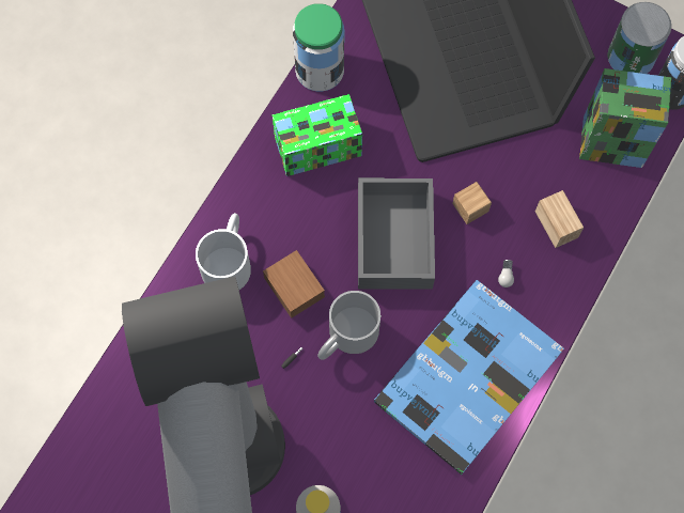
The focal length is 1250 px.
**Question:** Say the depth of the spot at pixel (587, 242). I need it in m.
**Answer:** 1.86 m.

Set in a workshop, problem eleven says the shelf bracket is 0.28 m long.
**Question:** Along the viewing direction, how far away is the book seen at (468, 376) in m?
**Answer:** 1.77 m.

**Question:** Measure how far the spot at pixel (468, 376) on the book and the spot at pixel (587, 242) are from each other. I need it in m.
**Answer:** 0.28 m.

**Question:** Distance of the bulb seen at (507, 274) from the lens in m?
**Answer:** 1.82 m.

